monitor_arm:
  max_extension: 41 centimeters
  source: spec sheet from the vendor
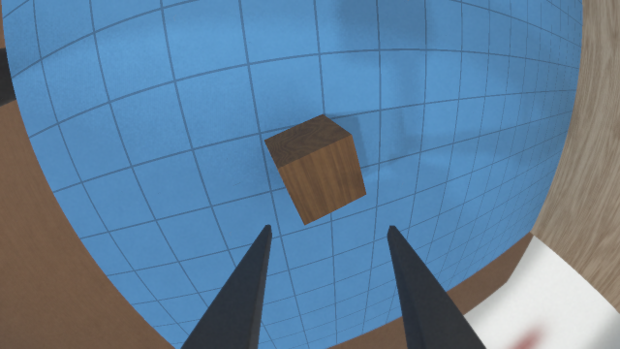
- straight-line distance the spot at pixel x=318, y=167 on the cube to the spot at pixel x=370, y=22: 13.2 centimeters
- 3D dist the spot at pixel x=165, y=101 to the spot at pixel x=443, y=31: 26.4 centimeters
